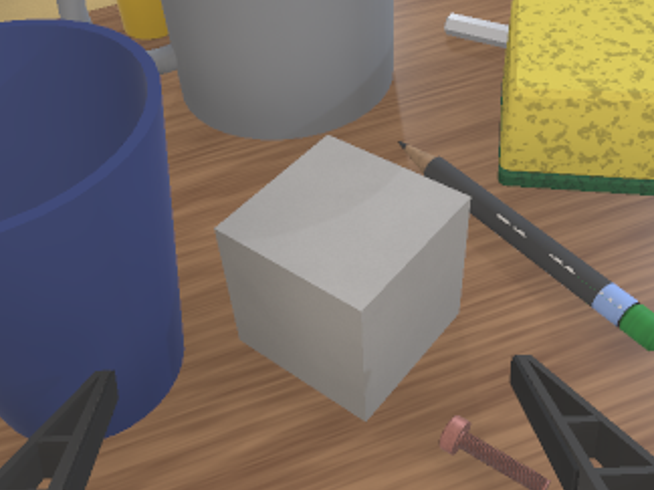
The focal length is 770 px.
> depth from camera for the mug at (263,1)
approx. 25 cm
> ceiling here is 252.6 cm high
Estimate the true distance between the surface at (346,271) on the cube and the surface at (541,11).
approx. 14.3 cm
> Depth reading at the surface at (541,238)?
approx. 23.4 cm
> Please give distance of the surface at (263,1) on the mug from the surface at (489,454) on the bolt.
approx. 15.7 cm
